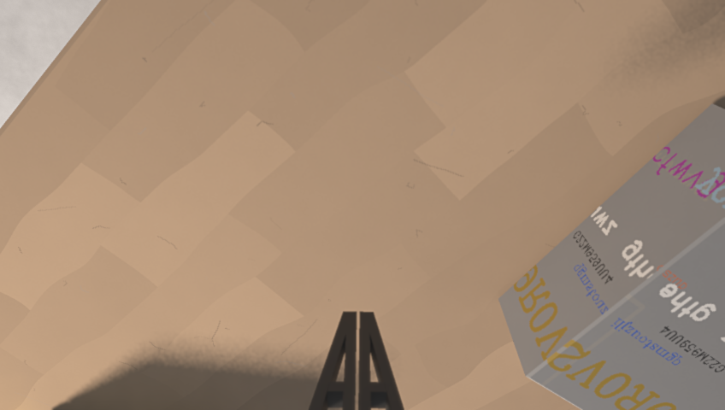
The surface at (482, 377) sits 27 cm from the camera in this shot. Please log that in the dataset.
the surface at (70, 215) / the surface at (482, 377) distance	23 cm
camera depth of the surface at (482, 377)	27 cm
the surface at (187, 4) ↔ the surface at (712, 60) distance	20 cm
